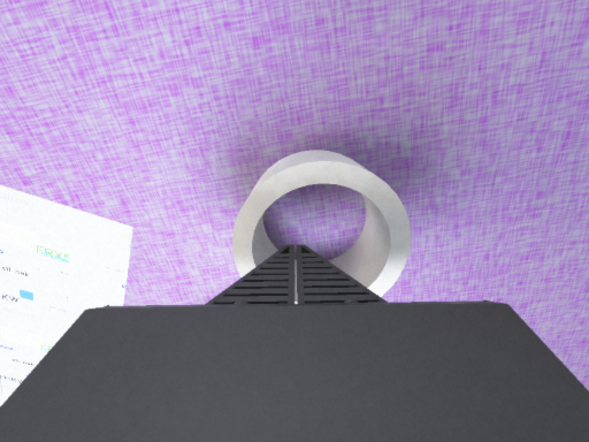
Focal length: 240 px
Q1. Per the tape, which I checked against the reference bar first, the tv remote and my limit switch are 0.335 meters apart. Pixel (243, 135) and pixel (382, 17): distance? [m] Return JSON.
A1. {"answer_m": 0.101}

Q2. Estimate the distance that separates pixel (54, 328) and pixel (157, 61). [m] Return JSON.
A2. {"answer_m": 0.249}

